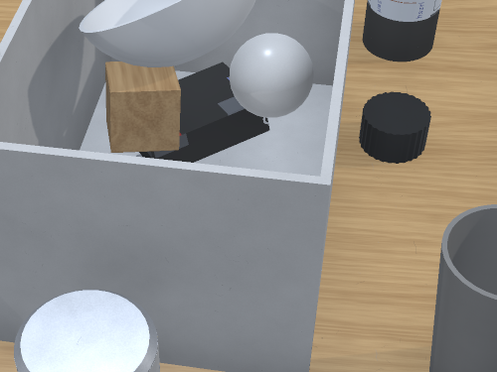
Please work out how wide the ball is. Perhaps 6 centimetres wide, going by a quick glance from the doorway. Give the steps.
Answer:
Distance ≈ 66.1 cm
Edge pixels: (230, 75), (313, 75)
Size in pixels = 313 - 230 = 83 px
Focal length ≈ 1000 px
Physical size = distance × size in pixels / focal length = 66.1 × 83 / 1000 = 5.5 cm
